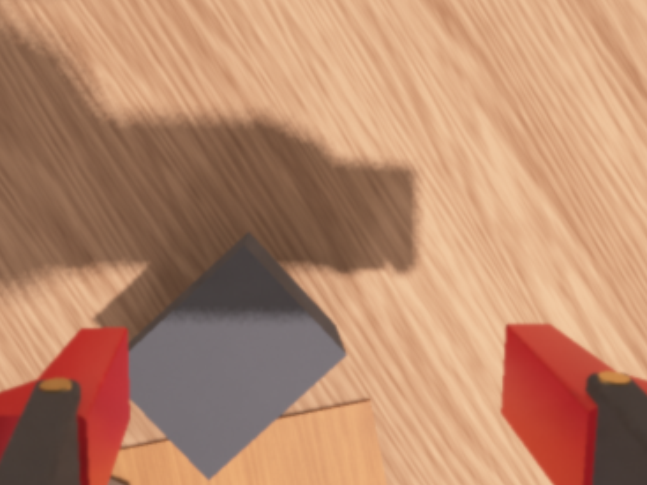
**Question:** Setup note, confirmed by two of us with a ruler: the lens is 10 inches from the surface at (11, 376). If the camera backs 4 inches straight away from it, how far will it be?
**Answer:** 14 inches

